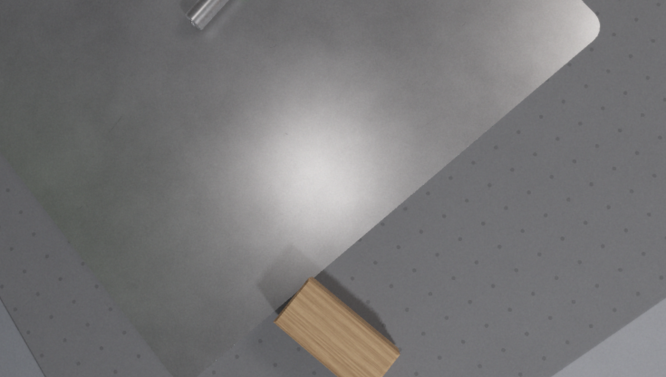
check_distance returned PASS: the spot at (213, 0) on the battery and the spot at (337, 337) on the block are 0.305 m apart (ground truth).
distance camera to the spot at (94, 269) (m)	0.477
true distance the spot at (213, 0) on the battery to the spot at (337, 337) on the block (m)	0.305
